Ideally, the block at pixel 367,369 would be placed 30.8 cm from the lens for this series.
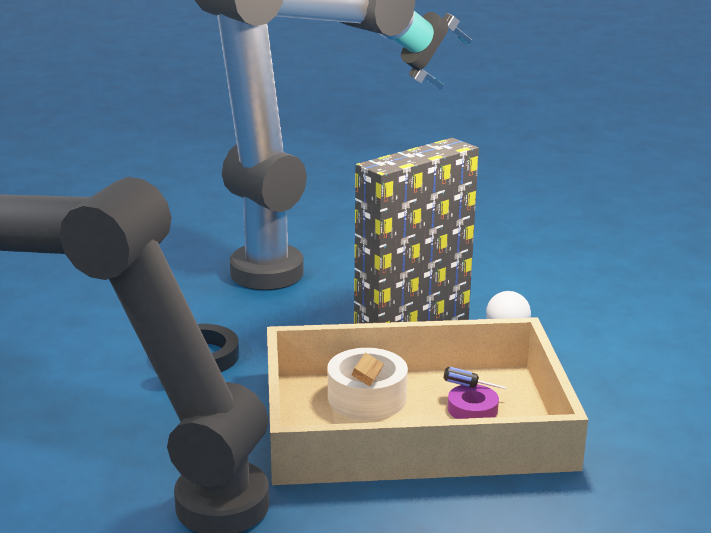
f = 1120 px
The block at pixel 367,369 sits 143.6 cm from the camera.
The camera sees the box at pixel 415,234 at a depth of 158 cm.
